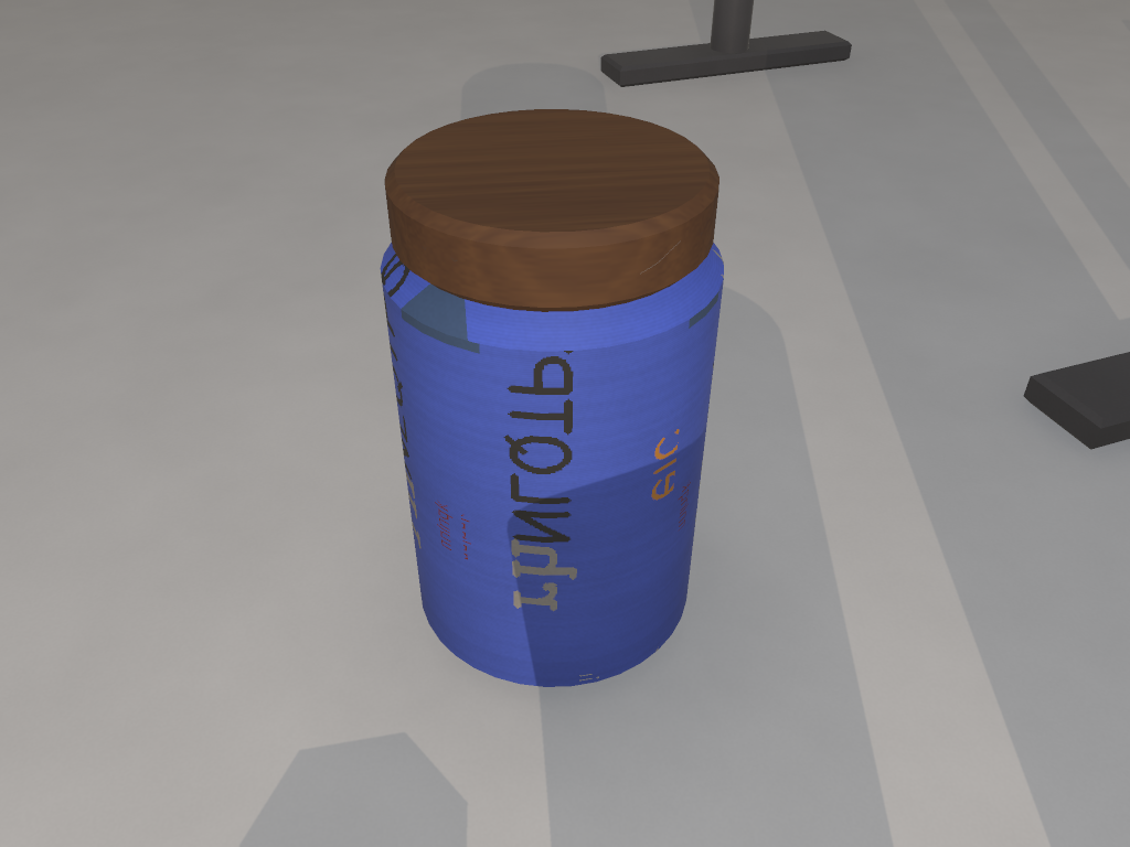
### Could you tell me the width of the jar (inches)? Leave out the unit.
2.5

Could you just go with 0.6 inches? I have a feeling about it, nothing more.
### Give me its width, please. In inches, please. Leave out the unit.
2.5

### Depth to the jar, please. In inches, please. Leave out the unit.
6.7

